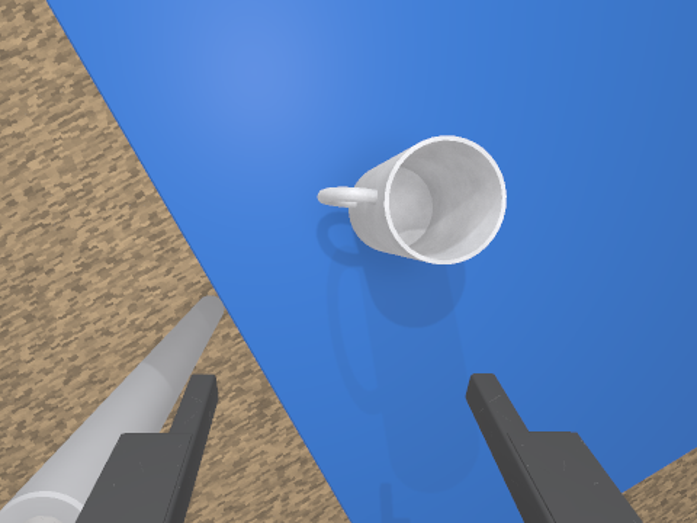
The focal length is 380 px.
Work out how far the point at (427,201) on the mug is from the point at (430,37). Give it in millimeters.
about 150 mm
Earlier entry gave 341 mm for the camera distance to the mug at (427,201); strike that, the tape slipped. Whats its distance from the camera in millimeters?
about 373 mm
